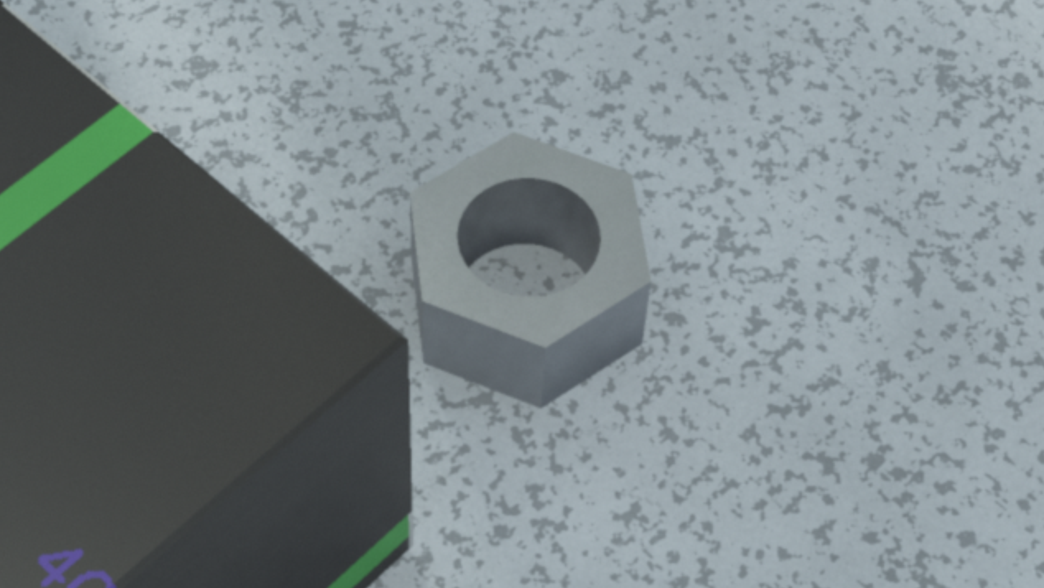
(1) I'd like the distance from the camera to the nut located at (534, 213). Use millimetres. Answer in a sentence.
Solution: That's 338 millimetres.
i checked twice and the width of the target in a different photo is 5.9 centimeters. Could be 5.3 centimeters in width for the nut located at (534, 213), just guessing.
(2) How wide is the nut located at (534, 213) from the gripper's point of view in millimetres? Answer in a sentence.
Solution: It's about 33 millimetres across.
